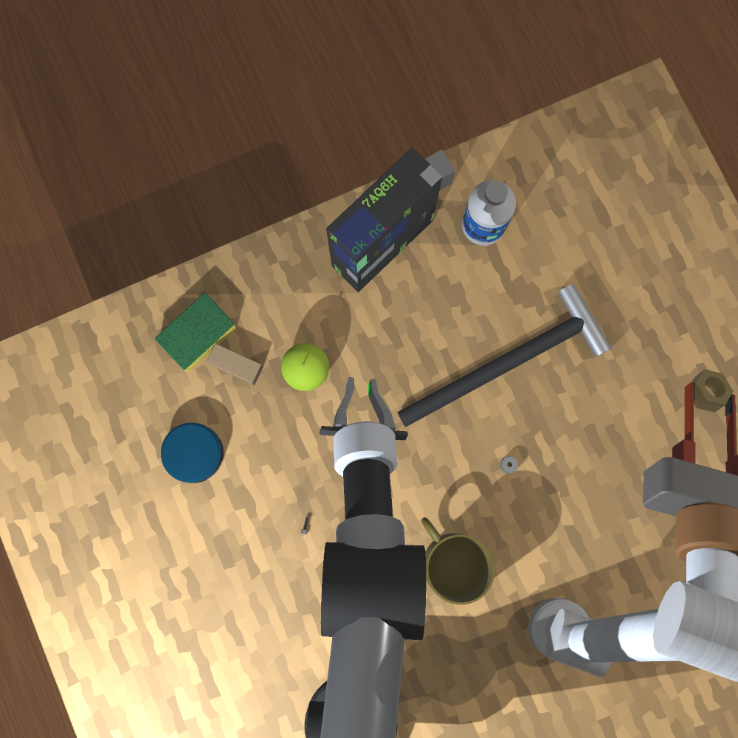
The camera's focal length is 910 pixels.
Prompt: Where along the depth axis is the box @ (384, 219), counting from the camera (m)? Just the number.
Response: 1.179

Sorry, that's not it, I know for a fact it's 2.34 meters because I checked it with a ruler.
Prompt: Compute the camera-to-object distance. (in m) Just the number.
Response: 2.34

